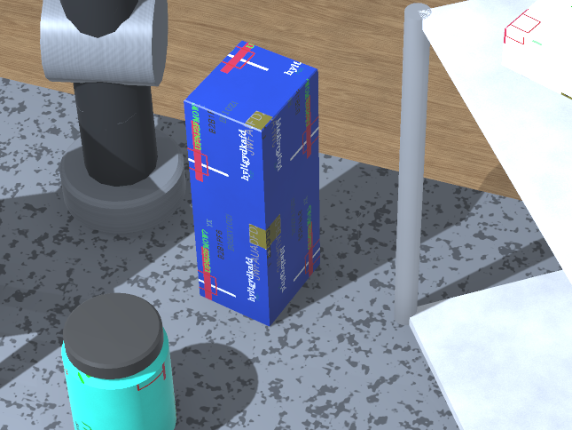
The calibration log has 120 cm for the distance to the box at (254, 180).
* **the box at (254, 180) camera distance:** 120 cm
